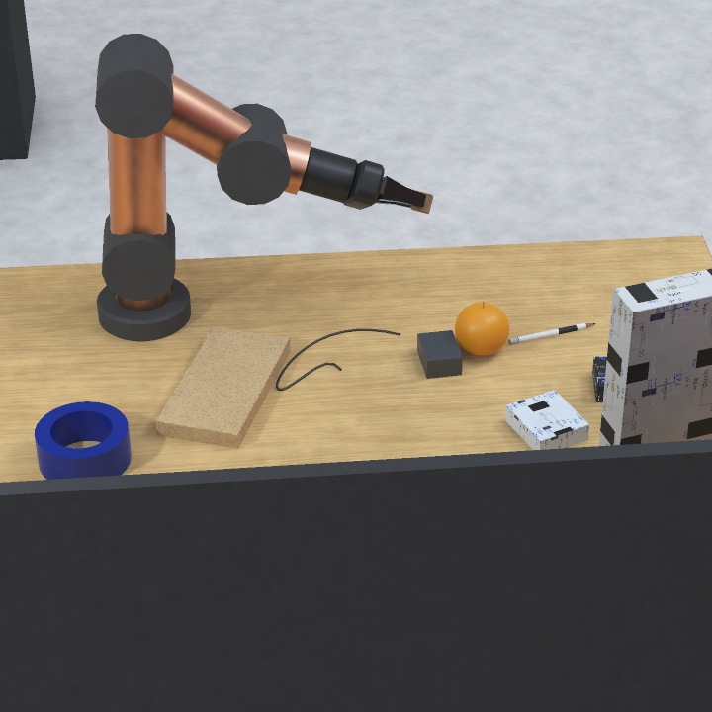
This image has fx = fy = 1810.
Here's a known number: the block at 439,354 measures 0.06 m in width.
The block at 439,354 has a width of 0.06 m.
